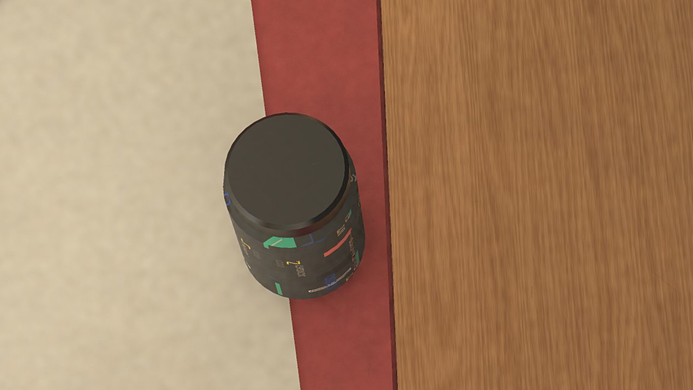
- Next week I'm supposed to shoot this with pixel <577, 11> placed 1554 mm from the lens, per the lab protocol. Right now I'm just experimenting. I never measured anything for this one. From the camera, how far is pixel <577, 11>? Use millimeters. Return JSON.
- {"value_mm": 1851}
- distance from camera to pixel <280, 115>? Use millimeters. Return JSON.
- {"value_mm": 973}
